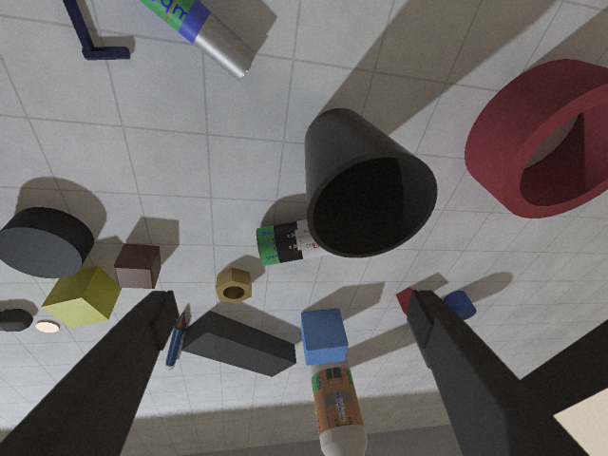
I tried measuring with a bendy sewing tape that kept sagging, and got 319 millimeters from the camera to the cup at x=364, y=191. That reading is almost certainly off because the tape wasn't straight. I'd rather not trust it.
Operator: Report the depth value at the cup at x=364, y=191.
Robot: About 201 millimeters
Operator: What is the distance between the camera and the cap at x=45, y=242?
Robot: About 210 millimeters
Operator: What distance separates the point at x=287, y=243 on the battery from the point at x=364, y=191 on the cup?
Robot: About 74 millimeters
